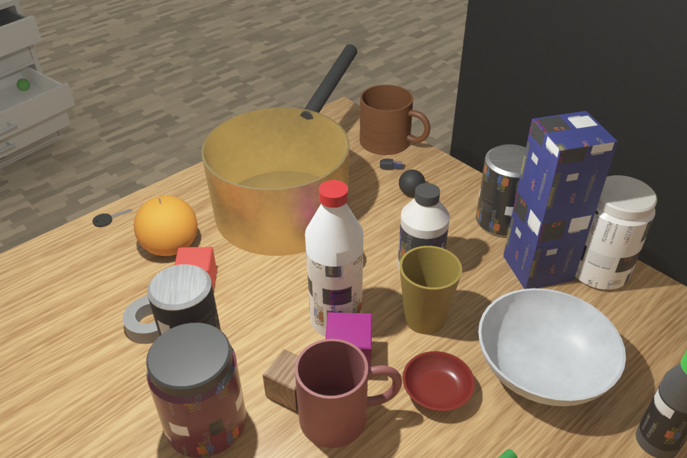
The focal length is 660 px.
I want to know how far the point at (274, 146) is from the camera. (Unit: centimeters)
100.2 cm.

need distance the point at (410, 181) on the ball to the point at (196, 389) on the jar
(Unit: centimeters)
48.5 cm.

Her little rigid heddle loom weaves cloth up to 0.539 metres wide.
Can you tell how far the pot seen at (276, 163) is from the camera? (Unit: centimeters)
102.2 cm.

